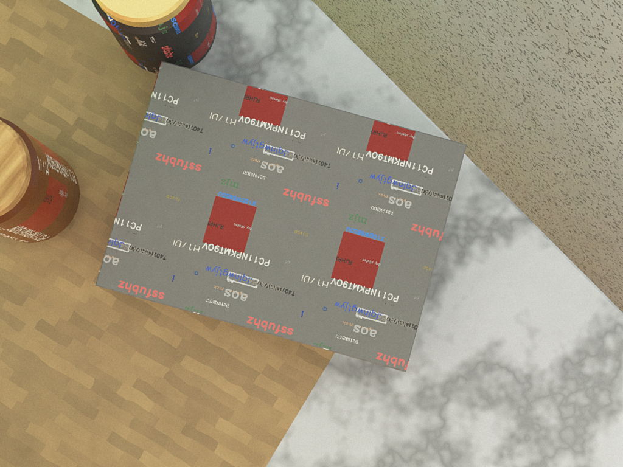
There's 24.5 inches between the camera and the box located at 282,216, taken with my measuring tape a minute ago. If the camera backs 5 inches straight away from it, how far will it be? 29.5 inches
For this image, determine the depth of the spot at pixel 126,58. 26.8 inches
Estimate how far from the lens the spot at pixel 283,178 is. 24.6 inches
